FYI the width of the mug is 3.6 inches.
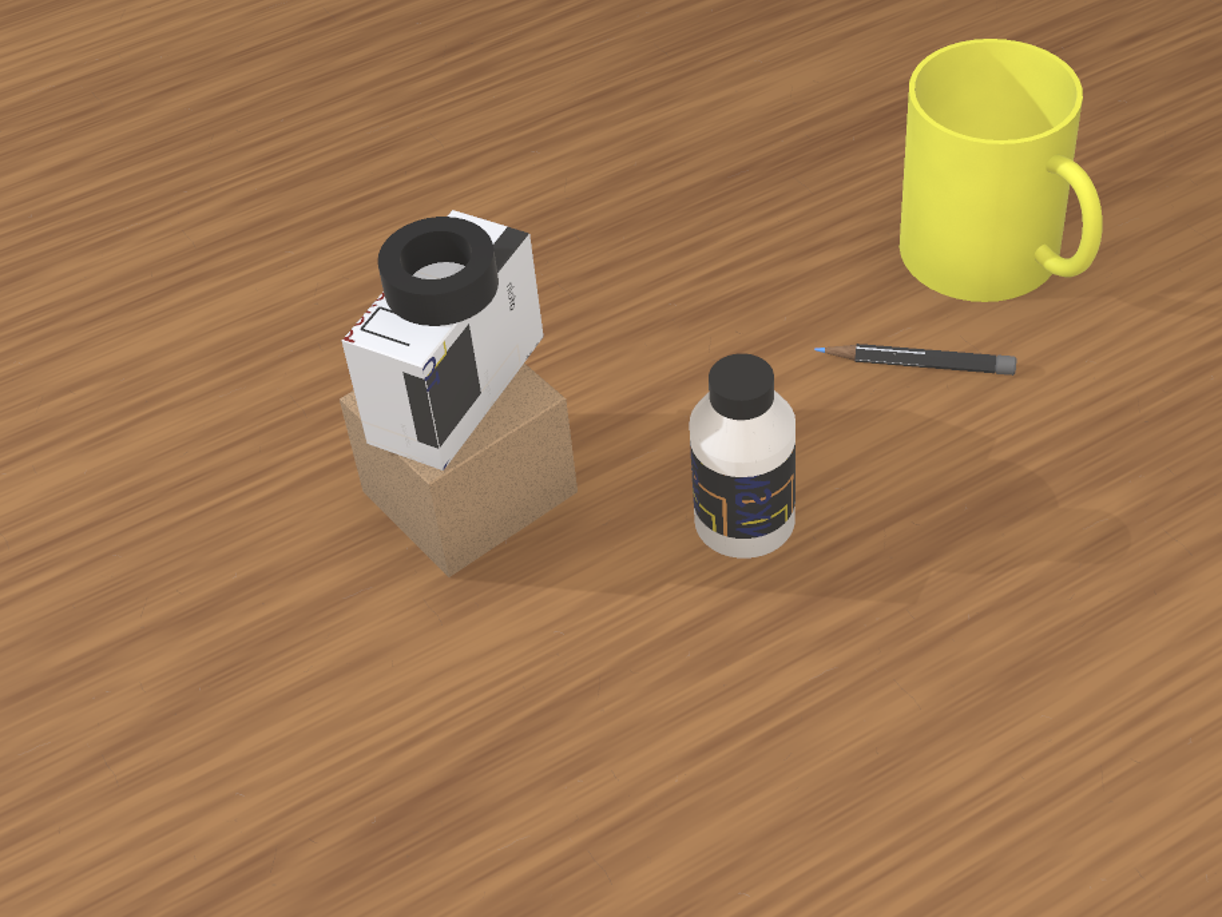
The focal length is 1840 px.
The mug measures 3.6 inches across.
